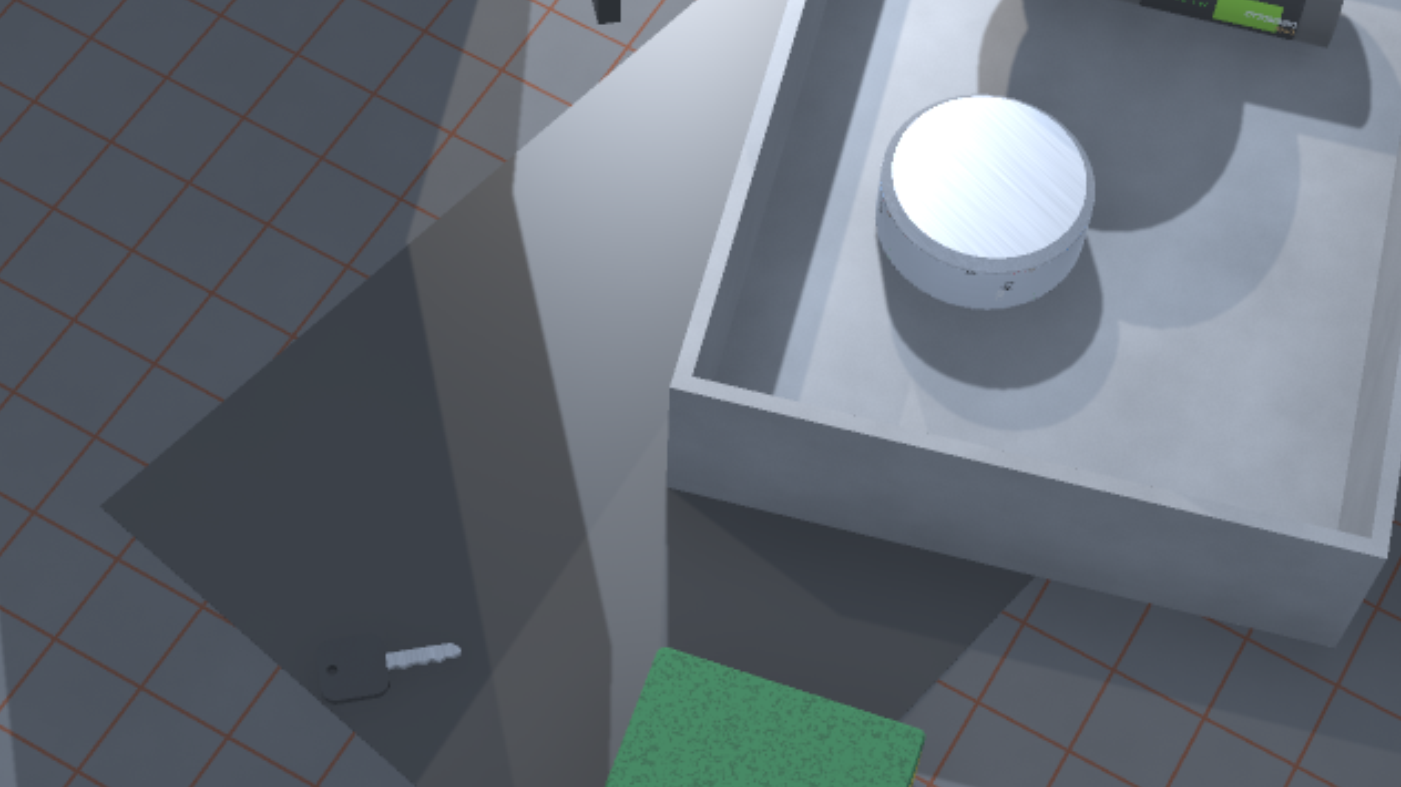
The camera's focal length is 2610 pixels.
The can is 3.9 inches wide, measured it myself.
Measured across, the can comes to 3.9 inches.
